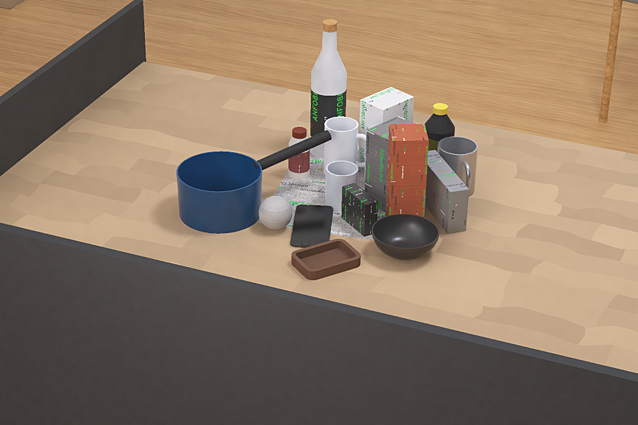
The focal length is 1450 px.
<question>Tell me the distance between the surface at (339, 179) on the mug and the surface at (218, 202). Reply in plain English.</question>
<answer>Around 0.25 m.</answer>
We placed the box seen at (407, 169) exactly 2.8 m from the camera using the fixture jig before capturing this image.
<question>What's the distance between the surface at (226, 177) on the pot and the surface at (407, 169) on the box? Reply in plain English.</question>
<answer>0.4 m</answer>
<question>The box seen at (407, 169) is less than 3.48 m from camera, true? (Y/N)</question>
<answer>Y</answer>
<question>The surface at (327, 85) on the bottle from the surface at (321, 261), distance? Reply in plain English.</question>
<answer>I get 0.46 m.</answer>
